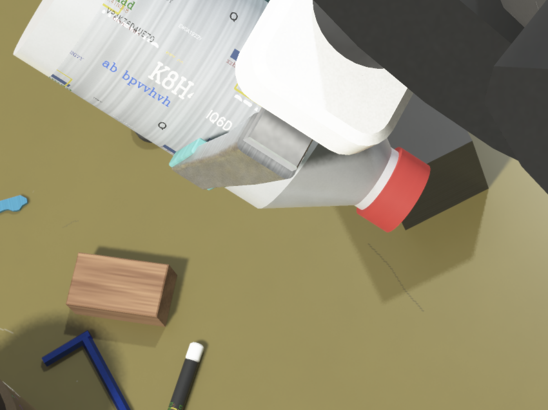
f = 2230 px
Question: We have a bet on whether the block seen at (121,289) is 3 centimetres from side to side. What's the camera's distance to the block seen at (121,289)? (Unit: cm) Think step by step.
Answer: Actual size ≈ 3.1 cm
Edge pixels: (117, 319), (125, 258)
Apparent size = sqrt((125 - 117)^2 + (319 - 258)^2) = 62 px
Depth = focal length * actual size / apparent size = 2230 * 3.1 / 62 = 111.5 cm
